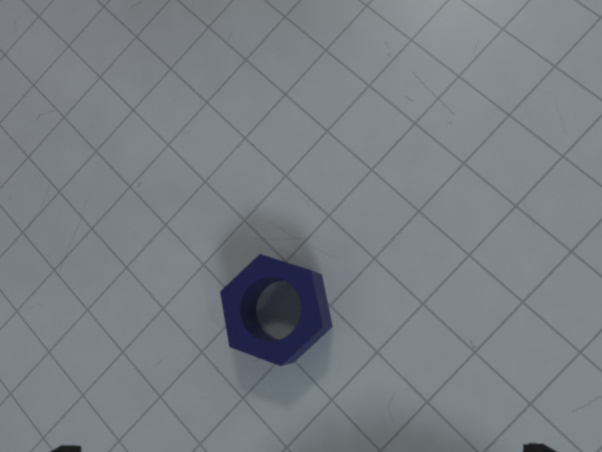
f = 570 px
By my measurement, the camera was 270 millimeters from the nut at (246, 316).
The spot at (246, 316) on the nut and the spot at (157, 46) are 164 millimeters apart.
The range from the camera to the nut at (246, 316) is 270 millimeters.
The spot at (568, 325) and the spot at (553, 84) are 112 millimeters apart.
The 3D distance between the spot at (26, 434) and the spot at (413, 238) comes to 227 millimeters.
